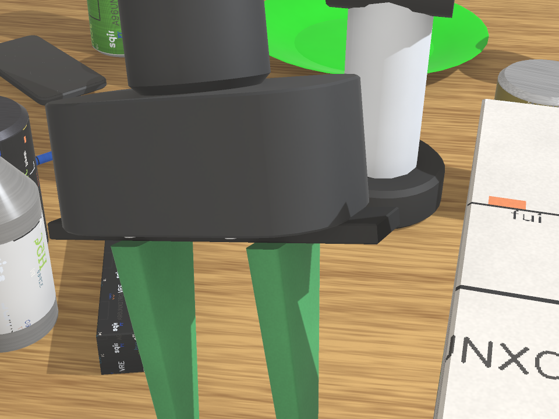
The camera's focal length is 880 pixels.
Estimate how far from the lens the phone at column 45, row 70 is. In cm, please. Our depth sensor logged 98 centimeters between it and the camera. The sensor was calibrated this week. 98
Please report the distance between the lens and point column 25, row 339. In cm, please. 61.4
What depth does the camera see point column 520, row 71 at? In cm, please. 72.3
